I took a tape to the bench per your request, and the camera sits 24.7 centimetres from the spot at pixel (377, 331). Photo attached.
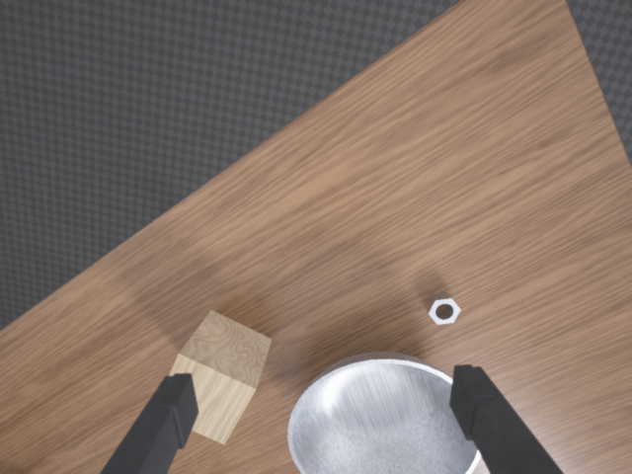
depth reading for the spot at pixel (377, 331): 24.7 centimetres
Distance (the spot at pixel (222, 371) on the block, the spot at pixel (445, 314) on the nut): 16.4 centimetres
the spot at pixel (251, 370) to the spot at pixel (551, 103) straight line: 26.1 centimetres
